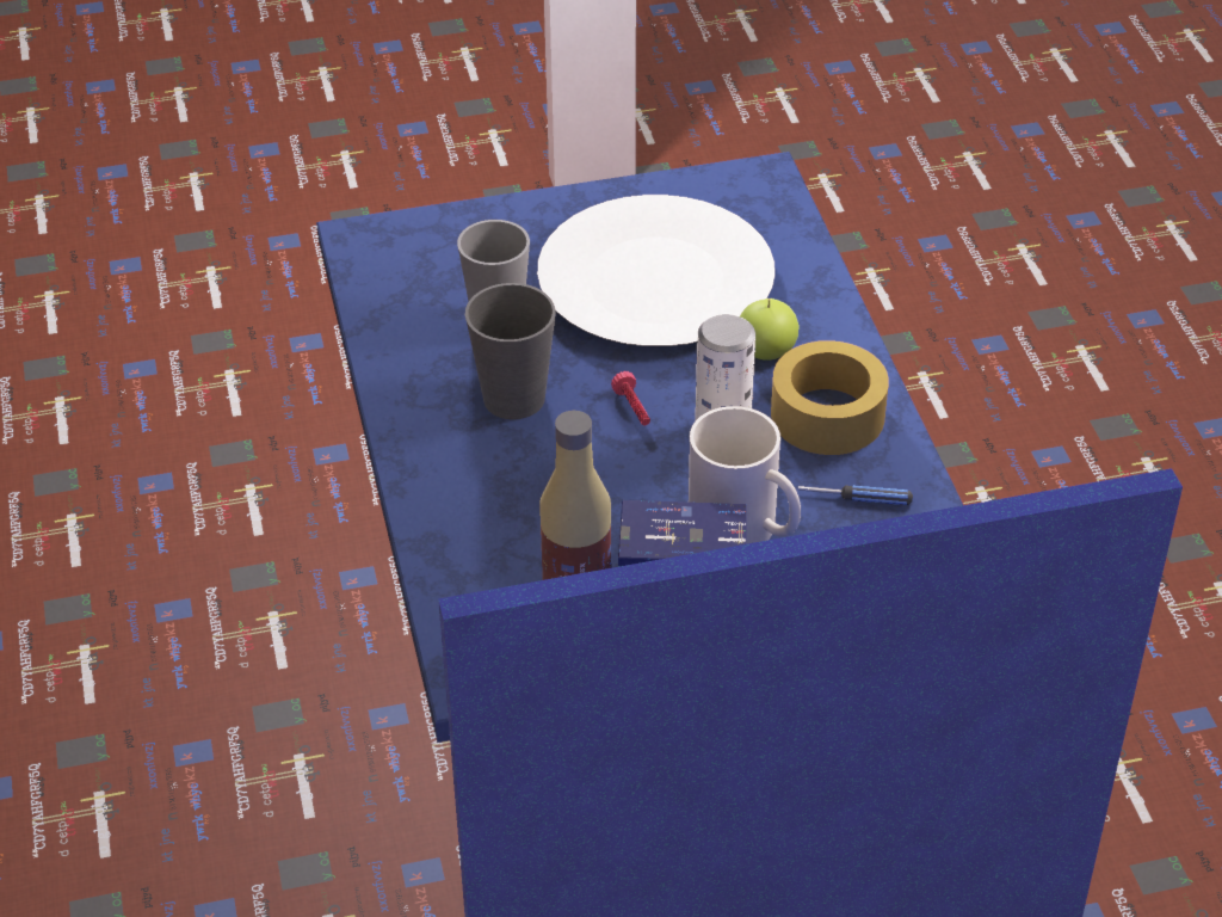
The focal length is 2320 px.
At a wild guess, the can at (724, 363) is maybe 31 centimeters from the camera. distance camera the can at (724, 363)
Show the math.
Actual span ≈ 5.2 cm
Endpoints: (697, 367), (753, 369)
Apparent span = √((753 - 697)² + (369 - 367)²) = 56 px
Distance from the camera = focal length · actual span / apparent span = 2320 · 5.2 / 56 = 215.4 cm
